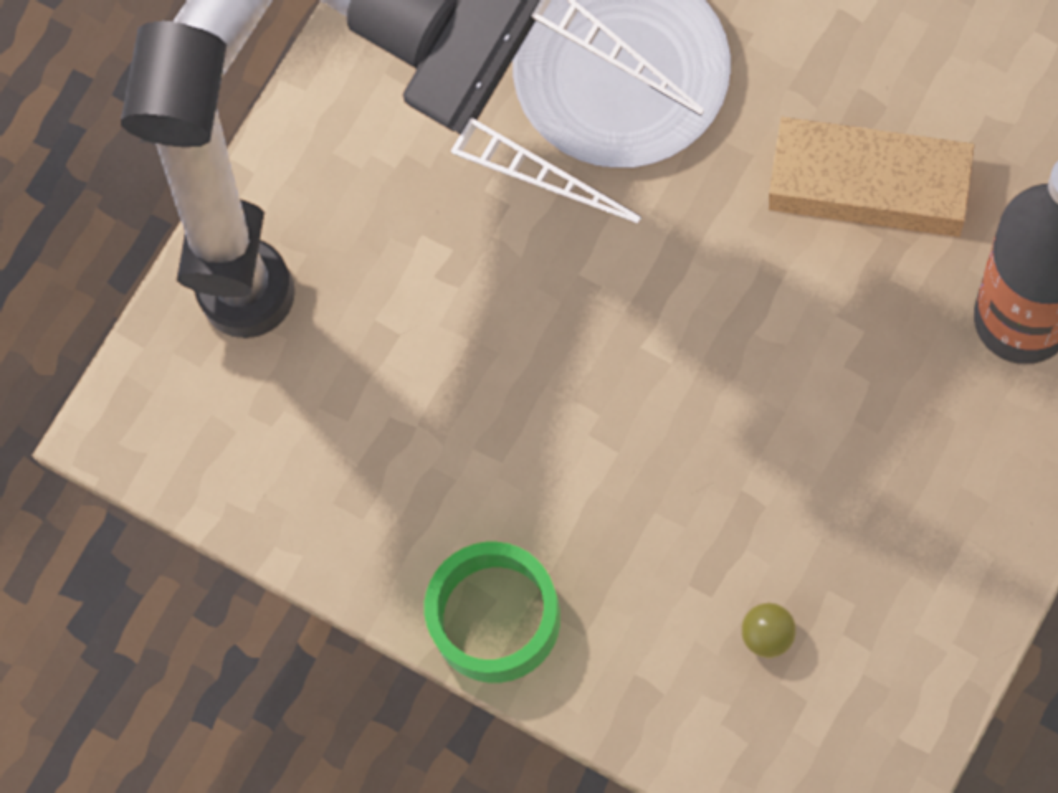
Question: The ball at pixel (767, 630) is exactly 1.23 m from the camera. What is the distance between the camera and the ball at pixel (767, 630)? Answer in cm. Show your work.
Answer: Depth ≈ 123.0 cm (your figure)
There's nothing to calculate: the depth is 123.0 cm.
